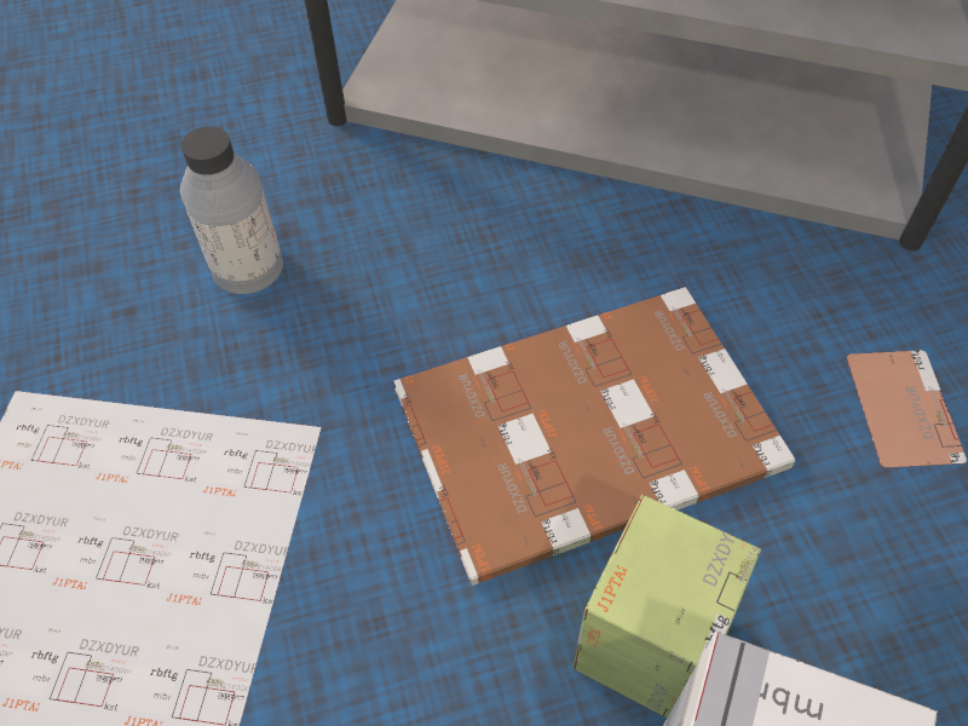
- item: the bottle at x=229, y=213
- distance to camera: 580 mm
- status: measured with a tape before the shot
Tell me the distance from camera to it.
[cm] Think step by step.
Distance from the camera ≈ 58.0 cm (as stated)
No estimate is needed, so the answer is 58.0 cm.
